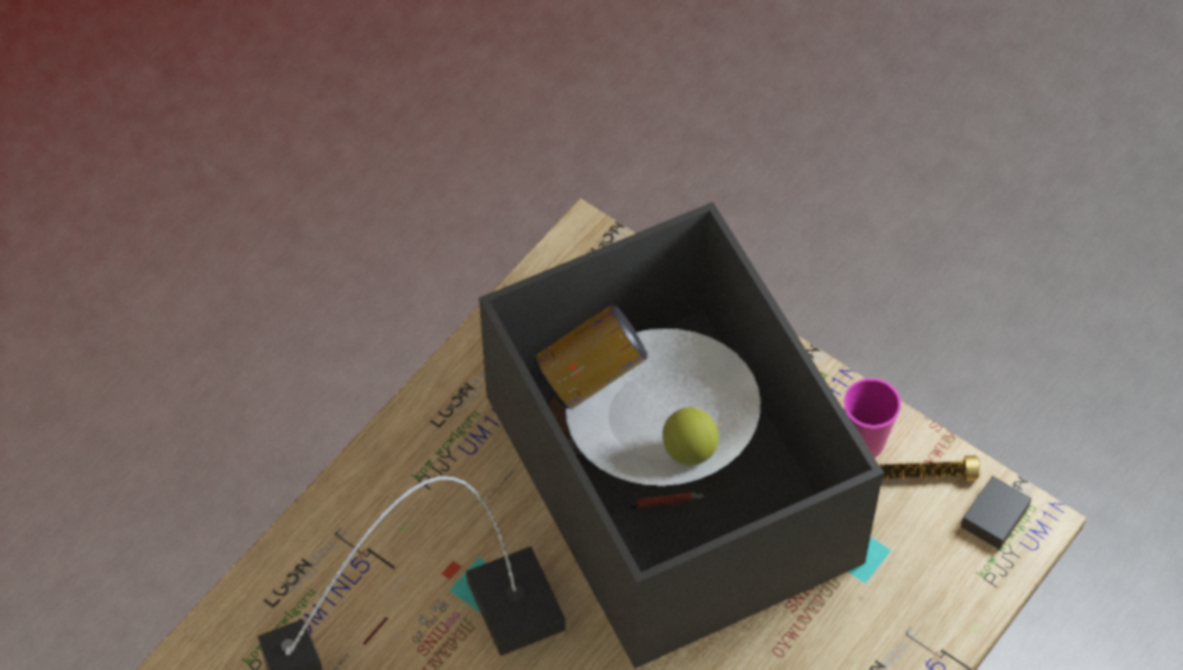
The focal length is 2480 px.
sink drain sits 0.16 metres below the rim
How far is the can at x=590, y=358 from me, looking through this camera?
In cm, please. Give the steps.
Actual size ≈ 7.2 cm
Opposite edges: (573, 331), (609, 385)
Size in pixels = √((609 - 573)² + (385 - 331)²) = 65 px
Depth = focal length × actual size / size in pixels = 2480 × 7.2 / 65 = 274.7 cm
